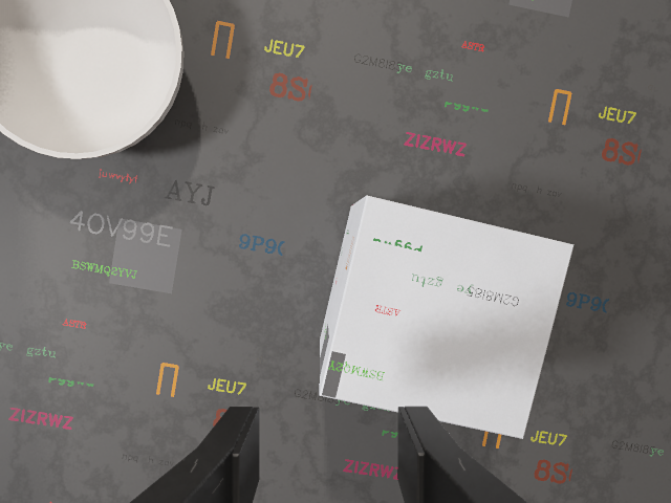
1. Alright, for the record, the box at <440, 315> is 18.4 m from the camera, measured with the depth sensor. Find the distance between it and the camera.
It looks closer to 18.4 cm, so I'd double-check that 18.4 m.
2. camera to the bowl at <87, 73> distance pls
25.8 cm
